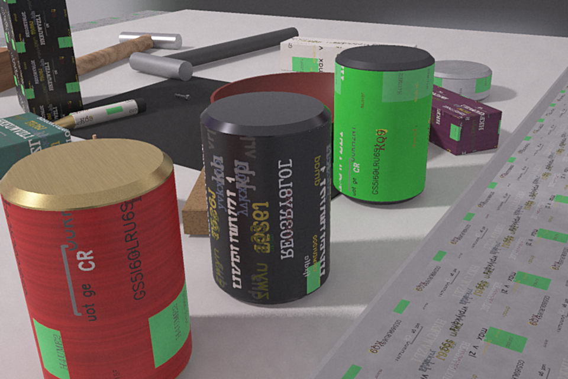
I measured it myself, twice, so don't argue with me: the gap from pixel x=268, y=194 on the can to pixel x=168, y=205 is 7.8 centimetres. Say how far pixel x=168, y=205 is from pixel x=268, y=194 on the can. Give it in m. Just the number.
0.078
